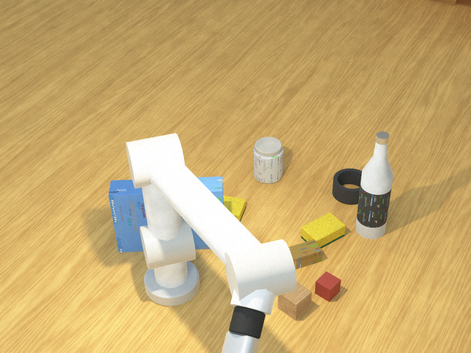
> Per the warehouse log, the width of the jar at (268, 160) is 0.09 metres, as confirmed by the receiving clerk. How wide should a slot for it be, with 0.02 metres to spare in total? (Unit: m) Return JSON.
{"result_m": 0.11}
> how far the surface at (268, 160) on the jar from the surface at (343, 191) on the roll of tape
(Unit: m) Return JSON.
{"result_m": 0.25}
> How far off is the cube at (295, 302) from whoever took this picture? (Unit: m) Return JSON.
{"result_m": 1.81}
